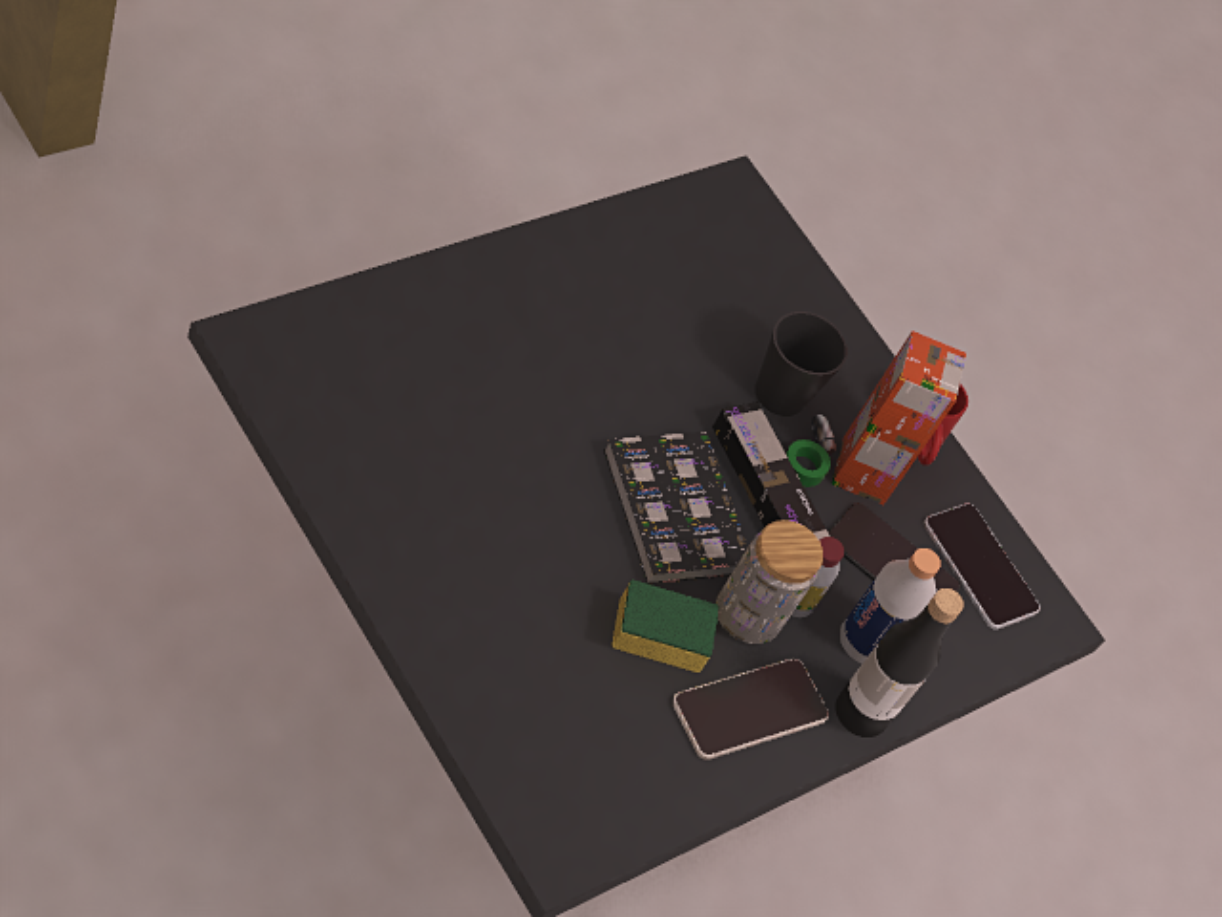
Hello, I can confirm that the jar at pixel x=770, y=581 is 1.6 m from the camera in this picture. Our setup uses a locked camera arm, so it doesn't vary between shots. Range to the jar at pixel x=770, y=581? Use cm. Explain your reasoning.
Depth: about 160.0 cm (as stated)
Answer: 160.0 cm
